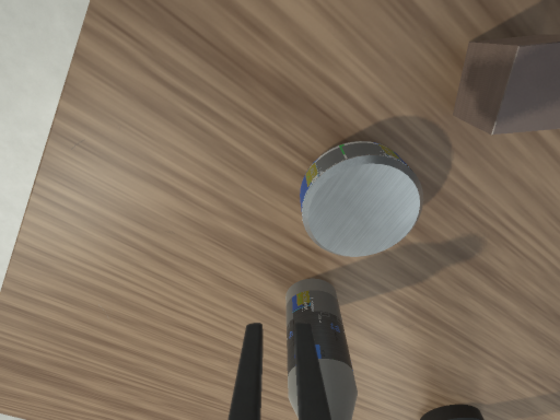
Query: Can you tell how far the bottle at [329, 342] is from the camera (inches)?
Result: 8.9 inches
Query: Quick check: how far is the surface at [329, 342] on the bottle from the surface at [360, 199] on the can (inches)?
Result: 4.6 inches
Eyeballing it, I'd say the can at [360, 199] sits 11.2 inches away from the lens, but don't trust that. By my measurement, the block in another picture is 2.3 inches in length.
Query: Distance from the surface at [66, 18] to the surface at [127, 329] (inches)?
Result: 30.9 inches
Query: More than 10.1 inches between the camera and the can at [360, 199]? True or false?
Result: false
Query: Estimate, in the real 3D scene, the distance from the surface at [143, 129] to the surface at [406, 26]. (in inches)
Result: 7.2 inches
